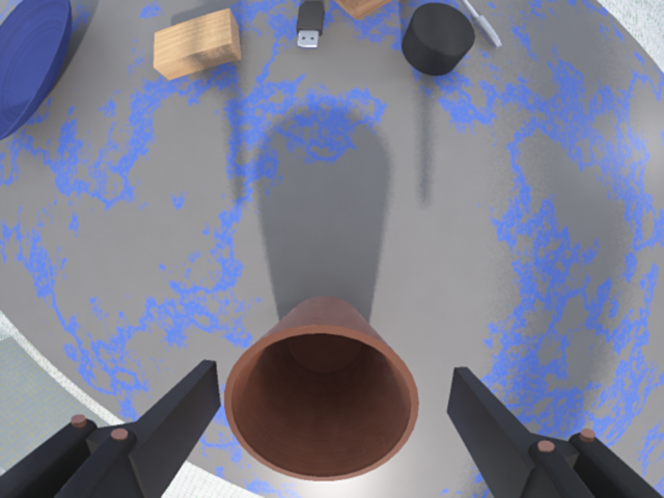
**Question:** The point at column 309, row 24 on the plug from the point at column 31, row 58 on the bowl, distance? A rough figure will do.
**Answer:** ~27 centimeters.

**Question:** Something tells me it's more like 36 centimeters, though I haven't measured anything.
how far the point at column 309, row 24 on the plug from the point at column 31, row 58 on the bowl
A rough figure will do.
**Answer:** ~27 centimeters.

